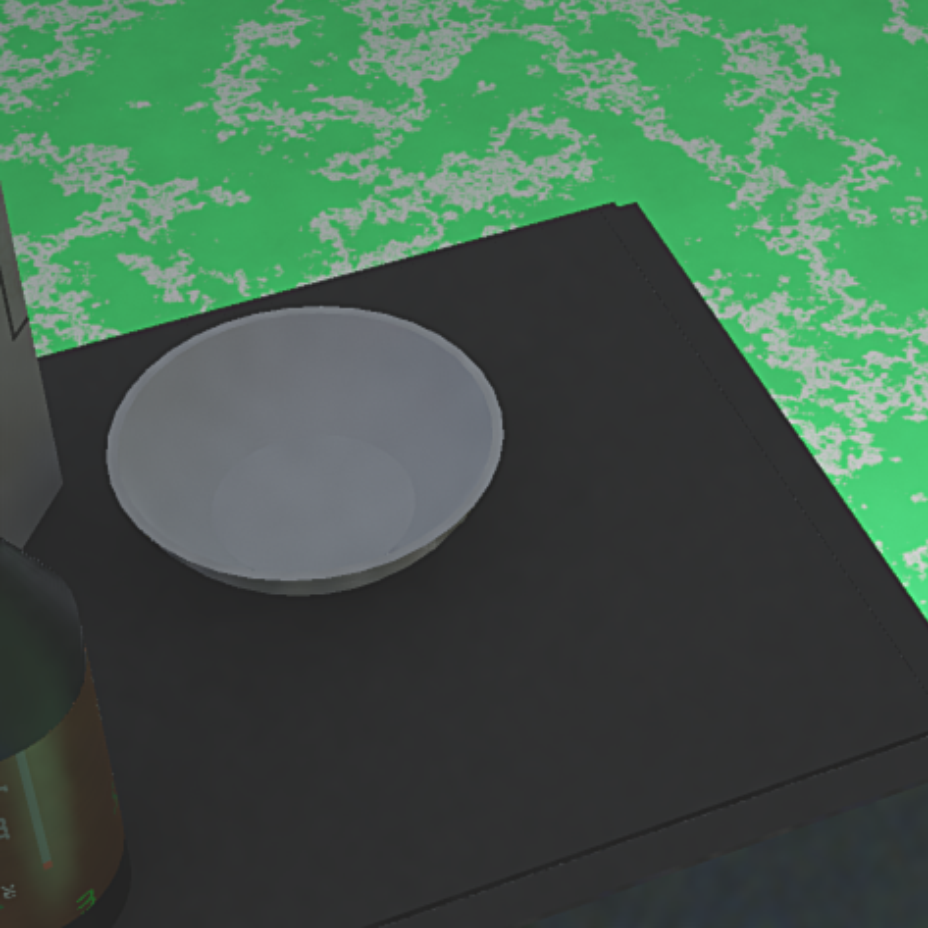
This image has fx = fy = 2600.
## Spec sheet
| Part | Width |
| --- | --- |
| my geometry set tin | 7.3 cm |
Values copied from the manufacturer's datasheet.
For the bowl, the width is 10.9 cm.
